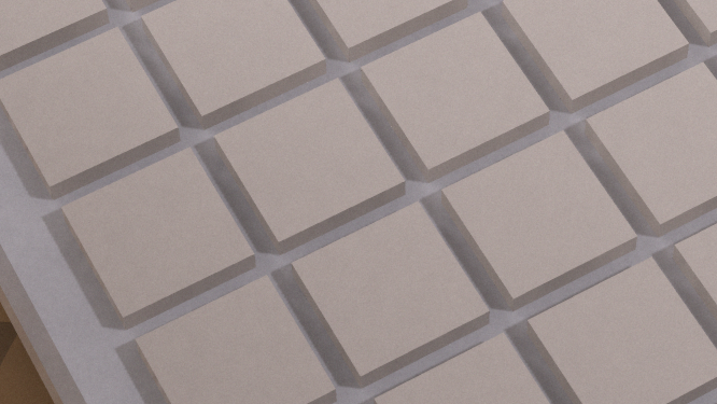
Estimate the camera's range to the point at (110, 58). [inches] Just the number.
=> 11.2
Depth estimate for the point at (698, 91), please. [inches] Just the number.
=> 11
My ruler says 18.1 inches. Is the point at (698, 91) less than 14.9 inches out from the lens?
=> Nope
